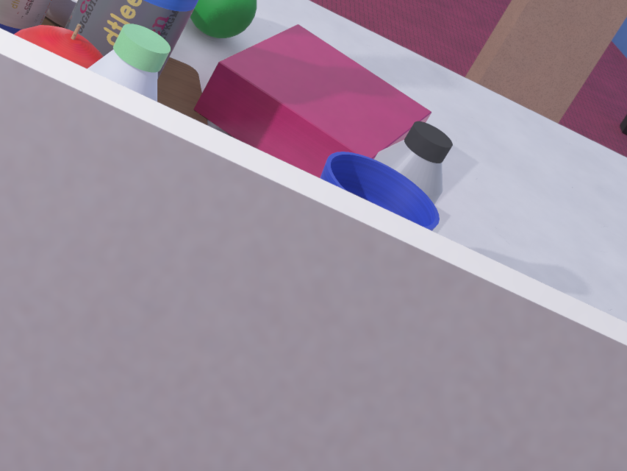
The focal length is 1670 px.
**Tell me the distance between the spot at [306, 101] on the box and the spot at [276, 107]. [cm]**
approx. 3.1cm

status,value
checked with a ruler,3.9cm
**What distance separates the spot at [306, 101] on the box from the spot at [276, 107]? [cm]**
3.9cm

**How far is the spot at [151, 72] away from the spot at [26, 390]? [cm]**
approx. 42.7cm

